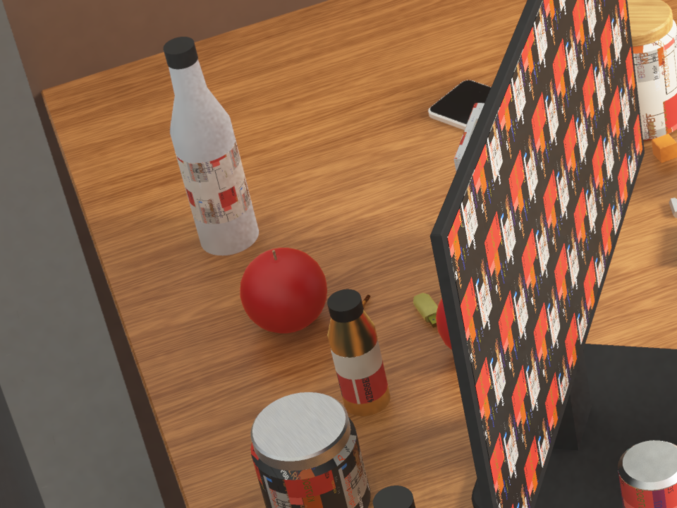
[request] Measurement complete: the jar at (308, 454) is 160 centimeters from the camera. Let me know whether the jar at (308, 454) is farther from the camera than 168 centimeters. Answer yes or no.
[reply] no
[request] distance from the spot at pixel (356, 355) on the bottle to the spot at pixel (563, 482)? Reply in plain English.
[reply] Straight line: 20 centimeters.
